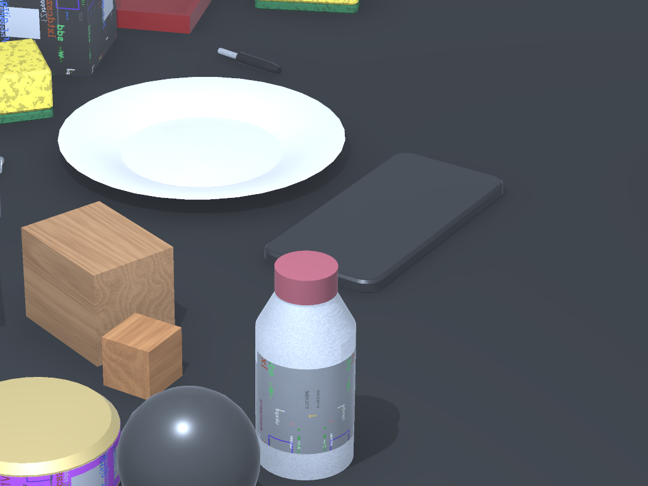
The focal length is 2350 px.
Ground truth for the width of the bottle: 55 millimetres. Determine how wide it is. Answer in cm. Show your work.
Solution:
Real size = 5.5 cm (given)
Answer: 5.5 cm
